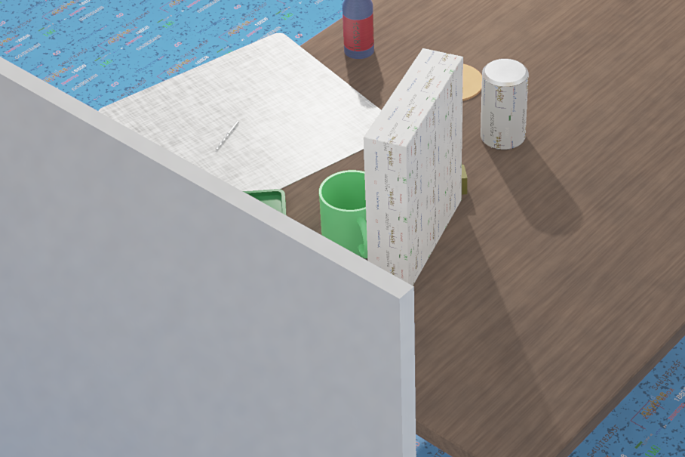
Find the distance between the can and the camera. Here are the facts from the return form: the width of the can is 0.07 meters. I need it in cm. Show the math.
Real span ≈ 7.0 cm (as stated)
Edges: (481, 104), (525, 105)
Span in pixels = sqrt((525 - 481)^2 + (105 - 104)^2) = 44 px
Focal length ≈ 1570 px
Depth = focal length * real span / span in pixels = 1570 * 7.0 / 44 = 249.8 cm
